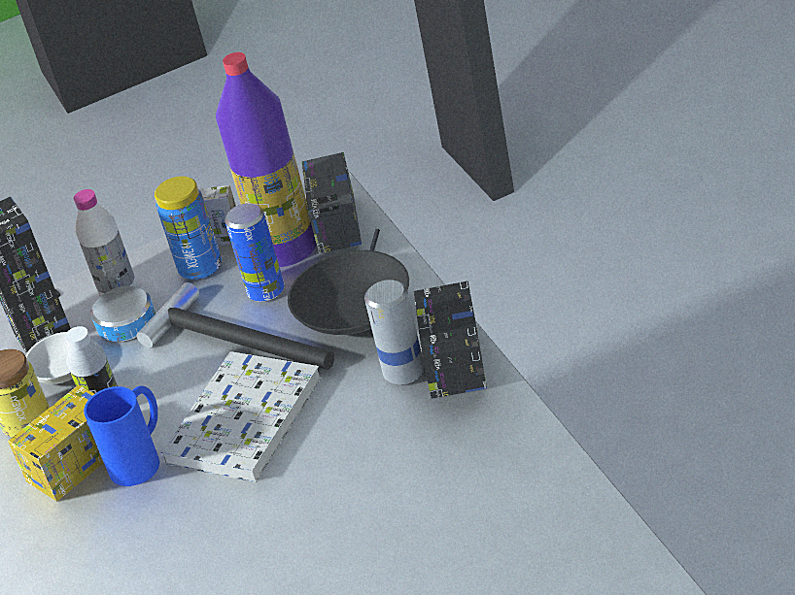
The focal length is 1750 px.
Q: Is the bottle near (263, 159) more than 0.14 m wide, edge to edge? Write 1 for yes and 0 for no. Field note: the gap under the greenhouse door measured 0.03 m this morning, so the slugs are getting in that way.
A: 0
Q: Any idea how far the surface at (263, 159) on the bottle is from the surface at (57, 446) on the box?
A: about 0.48 m
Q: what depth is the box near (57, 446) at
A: about 2.16 m
